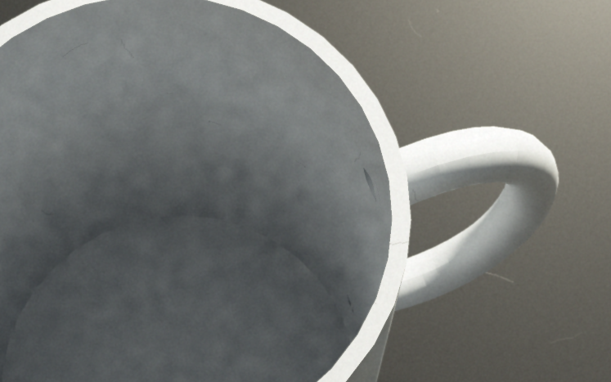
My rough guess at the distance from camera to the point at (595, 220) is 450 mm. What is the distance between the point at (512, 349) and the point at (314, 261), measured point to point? 50 mm
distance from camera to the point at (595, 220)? Around 393 mm.
